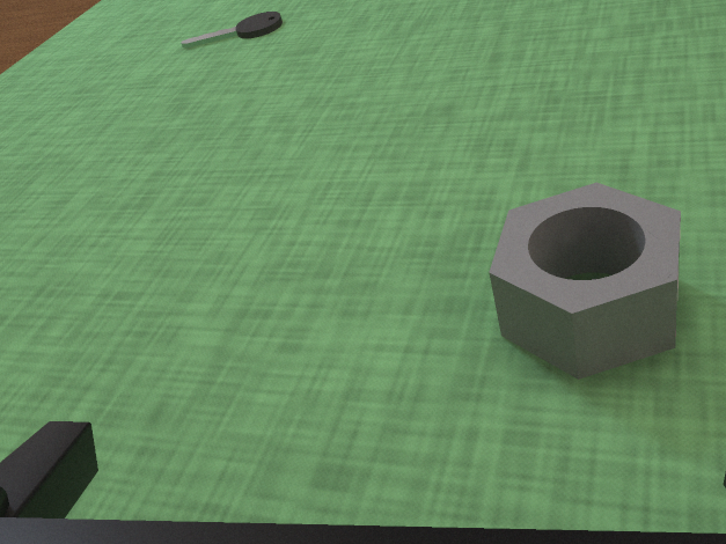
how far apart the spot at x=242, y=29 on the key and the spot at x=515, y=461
about 28.5 centimeters
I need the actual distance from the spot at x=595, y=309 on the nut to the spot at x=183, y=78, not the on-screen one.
about 25.7 centimeters
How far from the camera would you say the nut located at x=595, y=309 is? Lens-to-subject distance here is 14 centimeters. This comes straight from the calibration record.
14 centimeters
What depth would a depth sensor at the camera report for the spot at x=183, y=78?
about 33.9 centimeters
